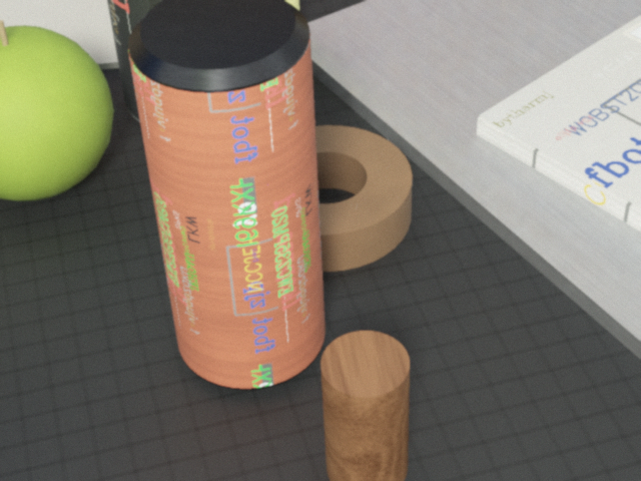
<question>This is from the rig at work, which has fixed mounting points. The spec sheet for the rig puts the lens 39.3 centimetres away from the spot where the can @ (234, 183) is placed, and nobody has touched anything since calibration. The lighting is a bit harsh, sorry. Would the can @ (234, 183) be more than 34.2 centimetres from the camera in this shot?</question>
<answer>Yes.</answer>
